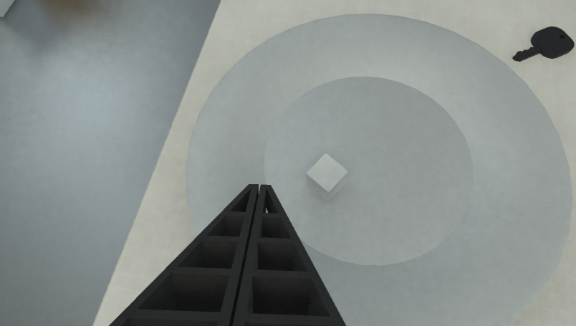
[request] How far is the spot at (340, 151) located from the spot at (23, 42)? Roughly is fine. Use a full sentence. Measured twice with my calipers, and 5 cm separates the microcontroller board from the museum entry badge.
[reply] The Euclidean distance from the spot at (340, 151) to the spot at (23, 42) measures 146 cm.
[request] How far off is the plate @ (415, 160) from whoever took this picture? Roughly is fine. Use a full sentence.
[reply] The scene depth at the plate @ (415, 160) is 26 cm.
